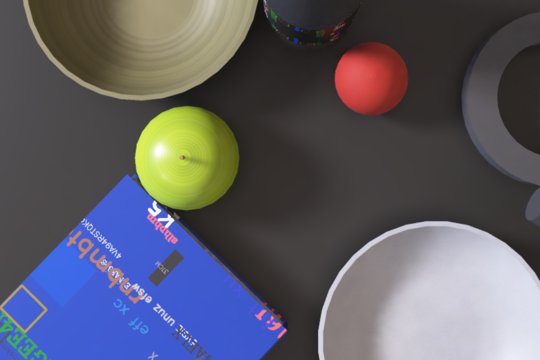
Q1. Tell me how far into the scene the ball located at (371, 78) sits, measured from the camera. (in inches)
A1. Roughly 24.9 inches.

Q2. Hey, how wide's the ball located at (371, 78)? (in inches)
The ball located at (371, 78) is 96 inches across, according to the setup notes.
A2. I think there's been a mix-up: it looks like 1.8 inches, not 96 inches.

